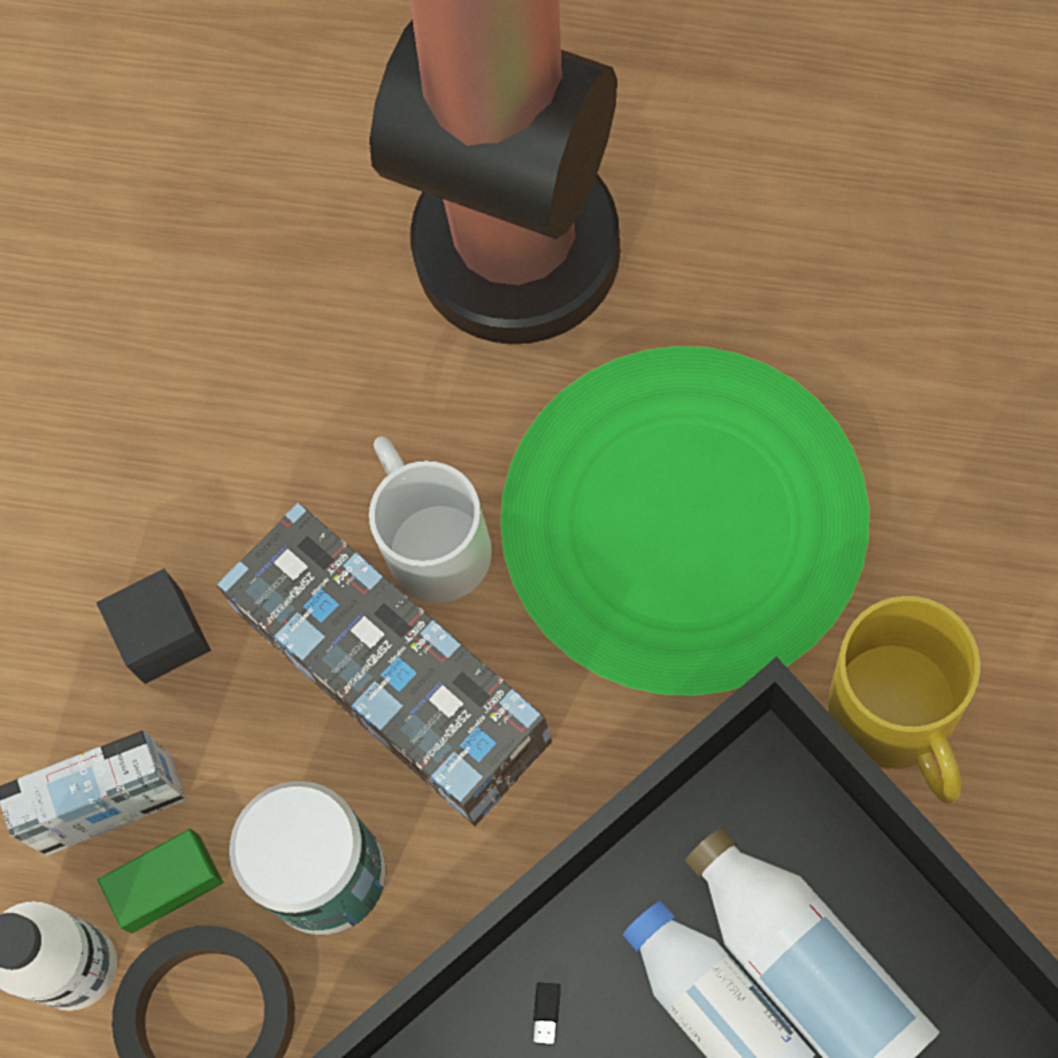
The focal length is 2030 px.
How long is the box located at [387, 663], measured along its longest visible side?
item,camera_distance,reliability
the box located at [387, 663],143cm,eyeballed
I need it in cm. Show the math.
Depth ≈ 123.4 cm
Opposite edges: (256, 545), (517, 778)
Apparent span = √((517 - 256)² + (778 - 545)²) = 350 px
Physical span = depth × apparent span / focal length = 123.4 × 350 / 2030 = 21.3 cm
